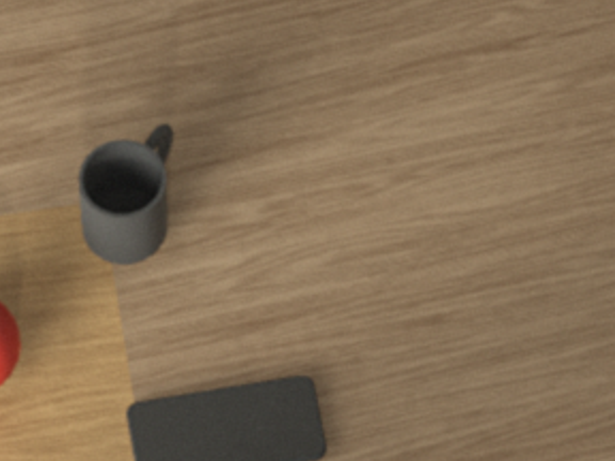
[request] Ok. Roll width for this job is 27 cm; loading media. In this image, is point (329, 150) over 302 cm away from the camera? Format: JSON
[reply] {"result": true}
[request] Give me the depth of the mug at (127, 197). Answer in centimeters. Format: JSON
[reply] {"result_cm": 383}
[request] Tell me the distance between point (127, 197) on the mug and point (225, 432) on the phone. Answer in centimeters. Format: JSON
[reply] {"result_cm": 21}
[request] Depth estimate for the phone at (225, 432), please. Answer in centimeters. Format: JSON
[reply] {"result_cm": 374}
